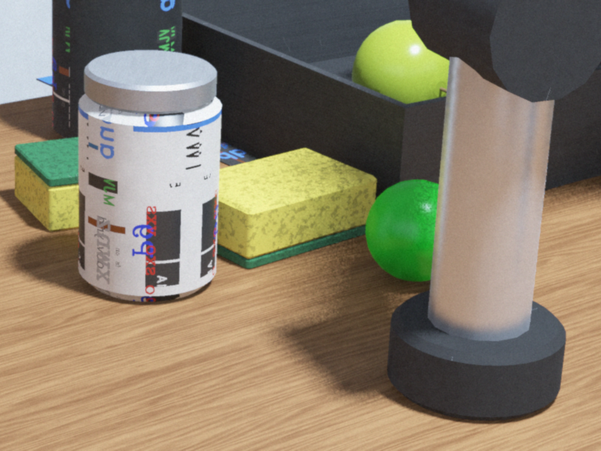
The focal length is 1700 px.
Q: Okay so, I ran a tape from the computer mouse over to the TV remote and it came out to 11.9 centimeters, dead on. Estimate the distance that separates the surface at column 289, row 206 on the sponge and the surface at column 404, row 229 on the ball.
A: Somewhere around 7.6 centimeters.
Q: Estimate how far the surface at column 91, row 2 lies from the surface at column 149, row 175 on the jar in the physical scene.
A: About 24.5 centimeters, straight-line.
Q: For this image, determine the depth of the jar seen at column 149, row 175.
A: That's 87.5 centimeters.
